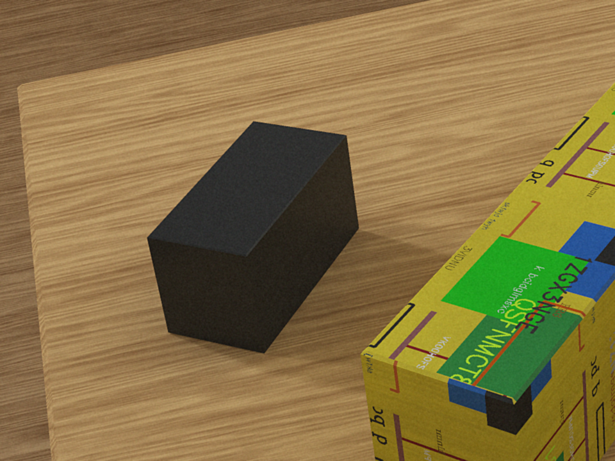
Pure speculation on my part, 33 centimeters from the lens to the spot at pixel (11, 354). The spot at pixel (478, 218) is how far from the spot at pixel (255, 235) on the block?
8.2 centimeters

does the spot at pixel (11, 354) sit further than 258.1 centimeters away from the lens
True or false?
false

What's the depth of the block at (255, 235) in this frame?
42.5 centimeters

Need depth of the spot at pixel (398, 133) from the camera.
52.1 centimeters

